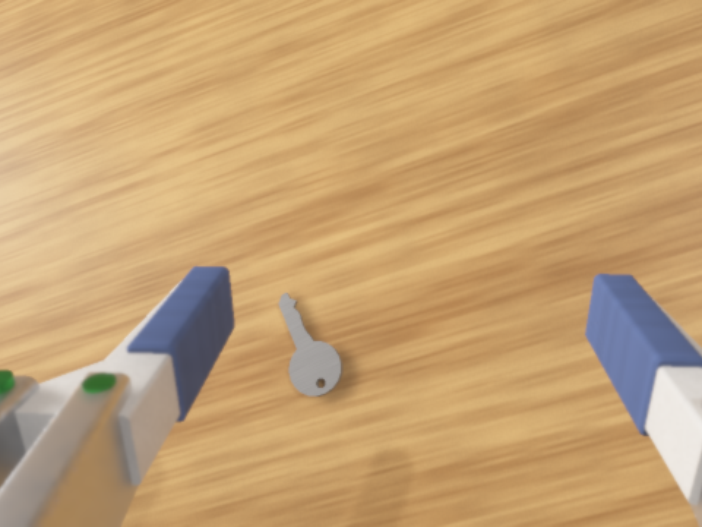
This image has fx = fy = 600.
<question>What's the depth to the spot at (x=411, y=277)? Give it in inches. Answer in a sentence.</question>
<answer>I'd estimate 9.6 in.</answer>
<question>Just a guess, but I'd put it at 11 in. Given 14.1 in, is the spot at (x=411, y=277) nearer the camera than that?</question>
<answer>Yes.</answer>
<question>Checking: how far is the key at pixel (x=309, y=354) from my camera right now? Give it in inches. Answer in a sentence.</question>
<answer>It's 9.6 in away.</answer>
